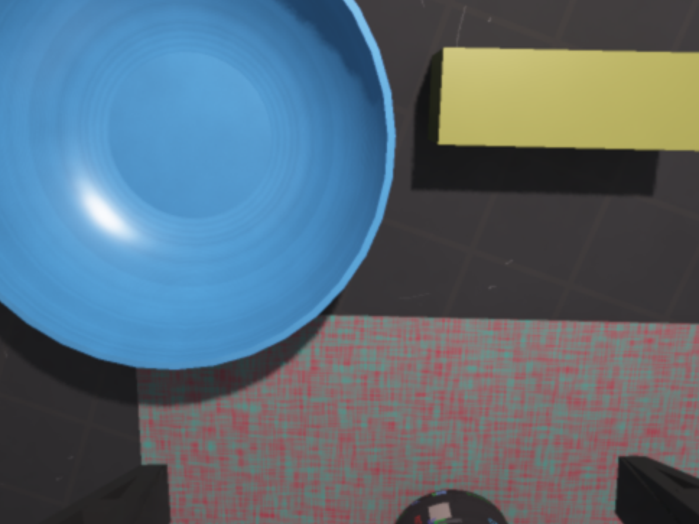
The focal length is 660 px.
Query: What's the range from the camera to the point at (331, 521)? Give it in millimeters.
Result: 369mm
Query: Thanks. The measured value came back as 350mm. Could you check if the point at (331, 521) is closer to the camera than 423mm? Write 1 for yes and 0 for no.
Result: 1
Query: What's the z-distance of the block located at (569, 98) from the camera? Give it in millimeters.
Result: 258mm
